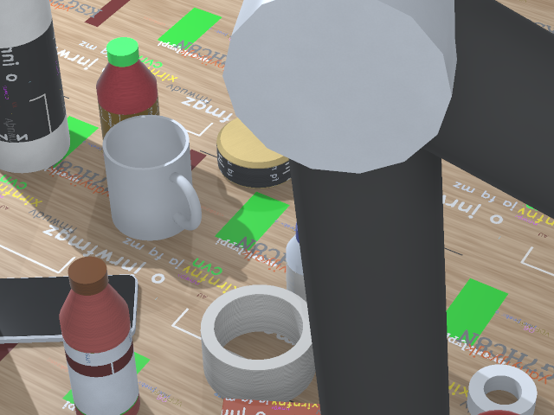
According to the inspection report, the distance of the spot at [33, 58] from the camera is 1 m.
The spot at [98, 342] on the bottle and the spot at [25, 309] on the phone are 0.14 m apart.
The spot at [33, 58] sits 1 m from the camera.
